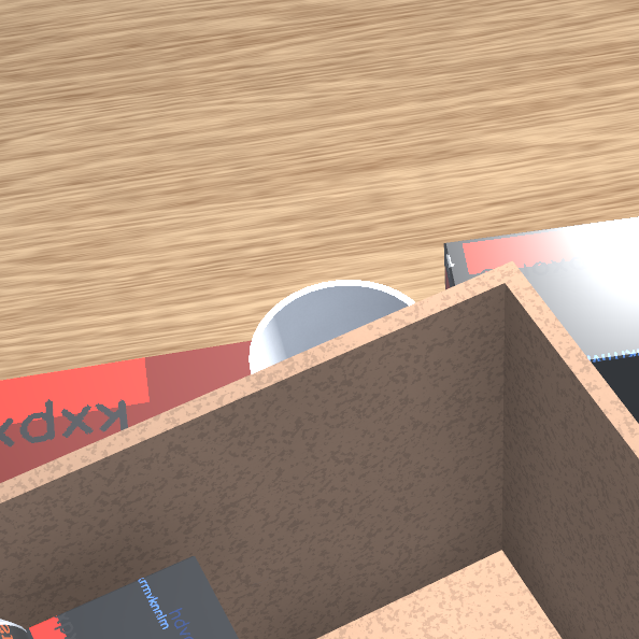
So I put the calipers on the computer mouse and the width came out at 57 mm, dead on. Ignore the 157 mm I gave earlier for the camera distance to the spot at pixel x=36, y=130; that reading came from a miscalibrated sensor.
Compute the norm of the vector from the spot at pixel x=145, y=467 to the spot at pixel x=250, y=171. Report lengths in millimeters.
1290 mm
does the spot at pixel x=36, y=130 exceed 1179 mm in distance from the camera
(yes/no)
yes
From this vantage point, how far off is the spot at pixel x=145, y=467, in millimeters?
586 mm
